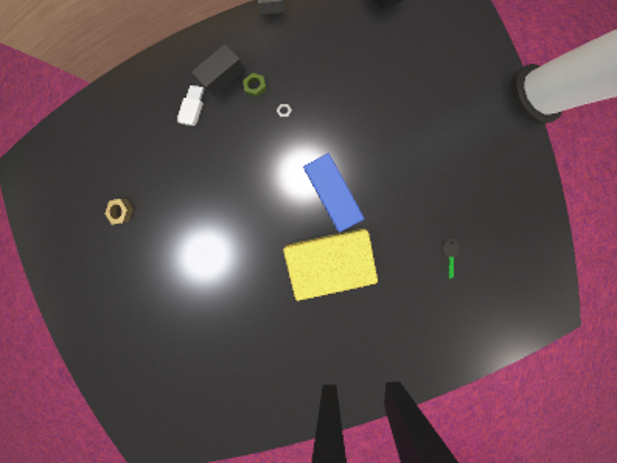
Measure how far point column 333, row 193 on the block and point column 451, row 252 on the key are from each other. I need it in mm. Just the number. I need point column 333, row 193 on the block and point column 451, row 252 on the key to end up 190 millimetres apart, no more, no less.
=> 179
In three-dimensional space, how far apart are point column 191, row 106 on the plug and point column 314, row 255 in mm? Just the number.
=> 243
